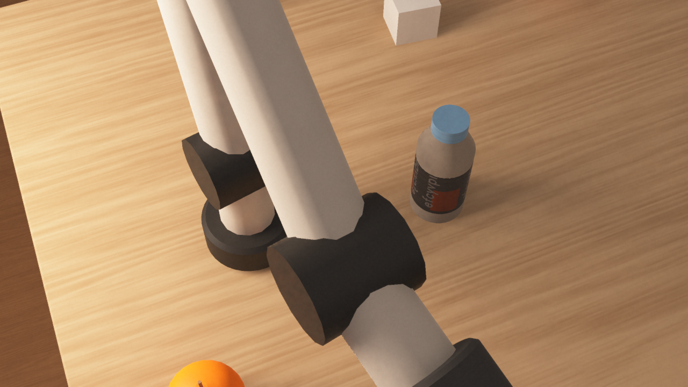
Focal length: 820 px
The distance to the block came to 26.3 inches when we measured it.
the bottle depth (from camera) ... 21 inches.
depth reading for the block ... 26.3 inches.
